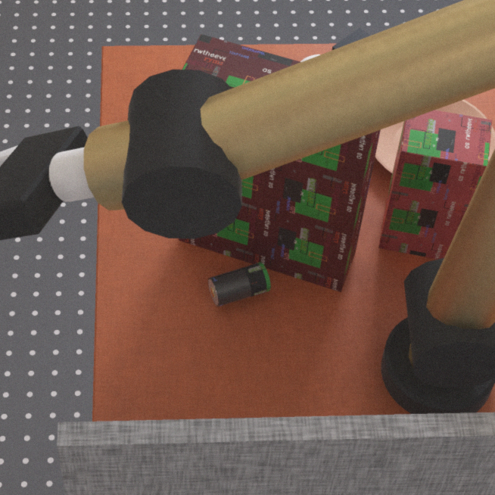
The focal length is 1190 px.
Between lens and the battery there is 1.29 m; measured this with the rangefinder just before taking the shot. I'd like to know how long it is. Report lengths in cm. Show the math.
Depth = 129.0 cm (given)
Edge pixels: (210, 293), (268, 275)
Apparent size = √((268 − 210)² + (293 − 275)²) = 61 px
Actual size = depth × apparent size ÷ focal length = 129.0 × 61 ÷ 1190 = 6.6 cm
